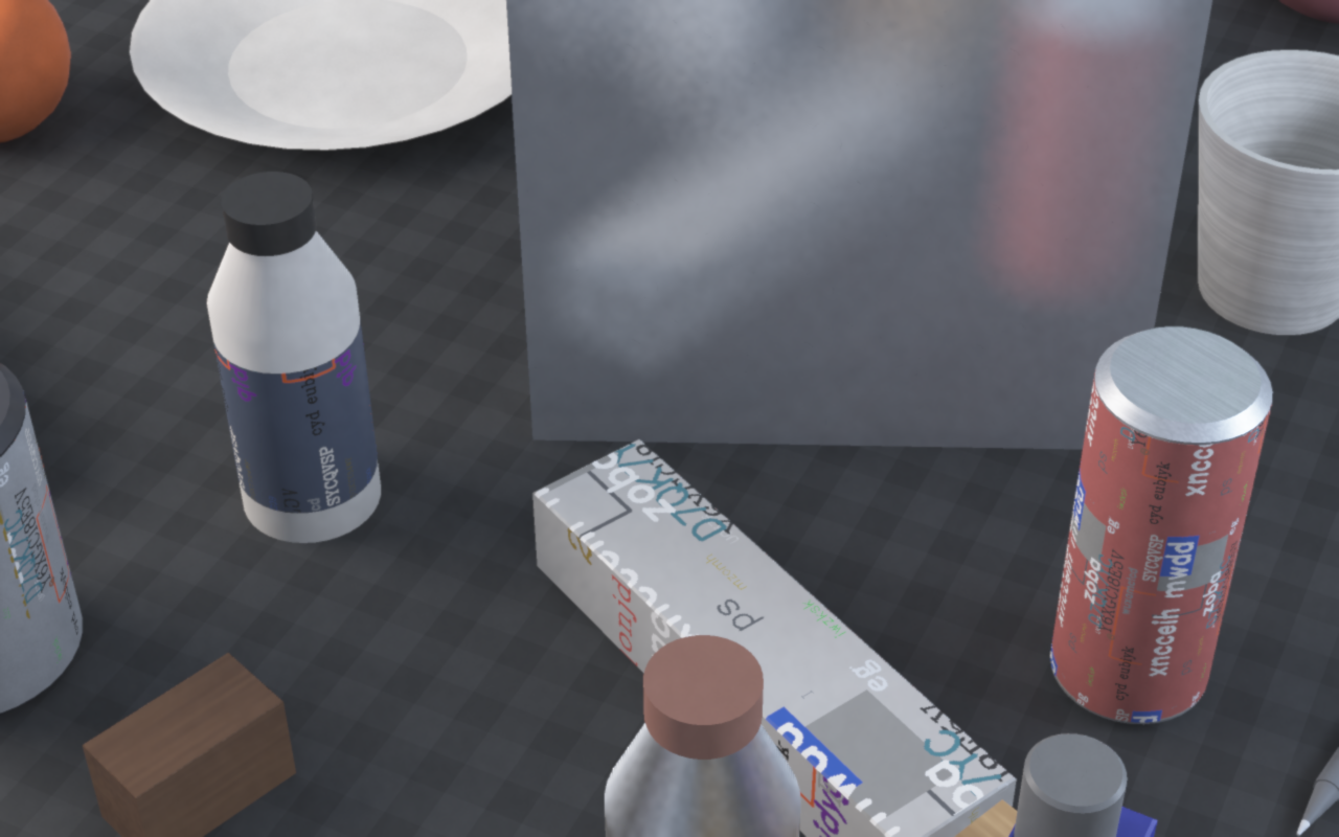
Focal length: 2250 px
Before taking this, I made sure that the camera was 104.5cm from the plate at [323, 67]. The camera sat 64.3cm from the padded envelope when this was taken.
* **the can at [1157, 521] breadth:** 5.2cm
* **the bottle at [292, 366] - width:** 5cm
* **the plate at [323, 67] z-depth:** 104.5cm
